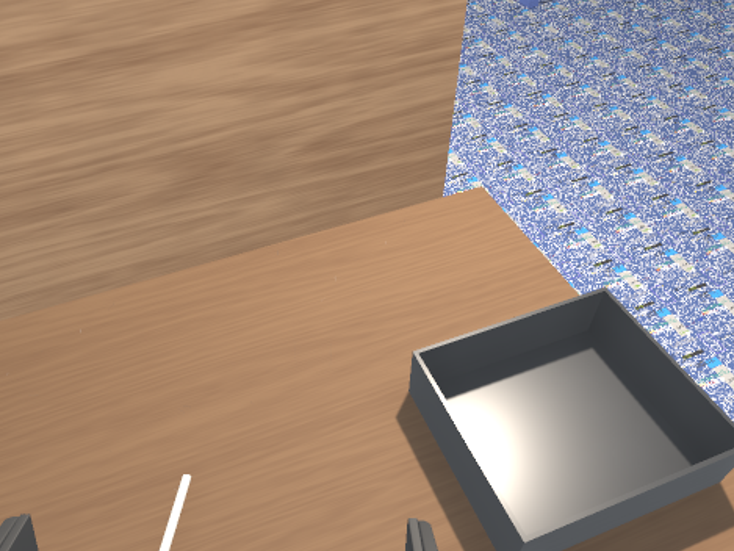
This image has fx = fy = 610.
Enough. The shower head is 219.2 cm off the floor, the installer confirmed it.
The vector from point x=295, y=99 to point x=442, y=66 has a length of 16.2 cm.
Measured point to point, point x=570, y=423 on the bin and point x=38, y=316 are 45.4 cm apart.
